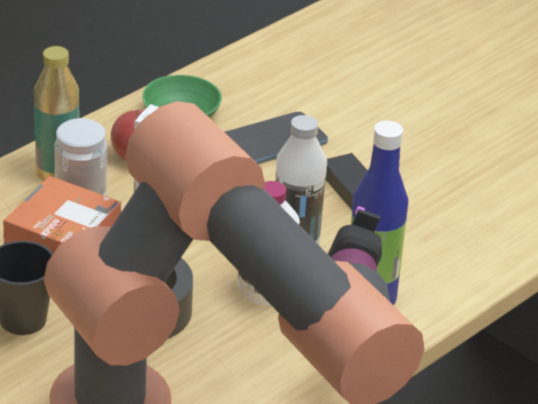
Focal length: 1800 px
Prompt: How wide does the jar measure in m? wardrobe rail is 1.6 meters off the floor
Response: 0.06

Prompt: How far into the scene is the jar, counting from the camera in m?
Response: 2.14

